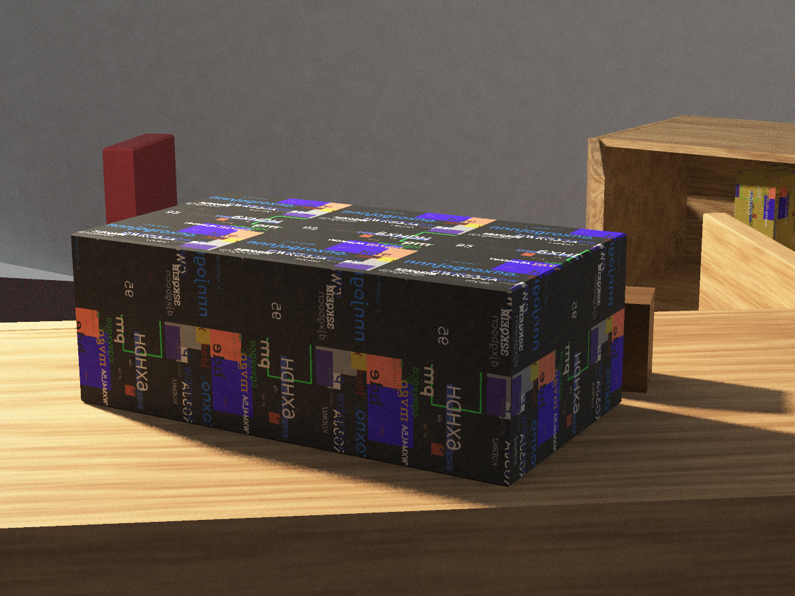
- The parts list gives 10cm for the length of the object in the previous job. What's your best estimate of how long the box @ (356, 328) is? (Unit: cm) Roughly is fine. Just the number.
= 19
